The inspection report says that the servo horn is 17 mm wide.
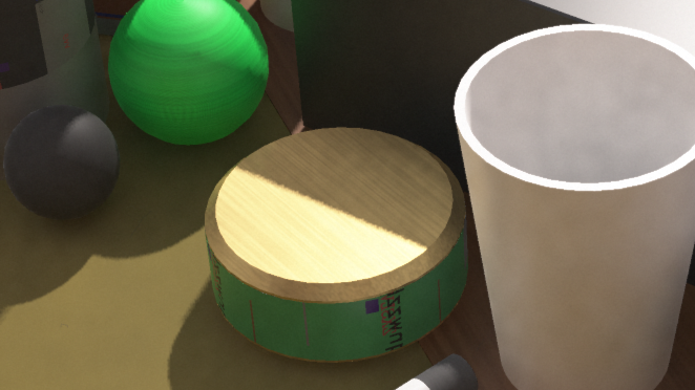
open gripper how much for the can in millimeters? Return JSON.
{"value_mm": 83}
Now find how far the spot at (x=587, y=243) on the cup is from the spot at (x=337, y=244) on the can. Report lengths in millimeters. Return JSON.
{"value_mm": 102}
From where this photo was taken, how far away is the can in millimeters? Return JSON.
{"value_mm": 720}
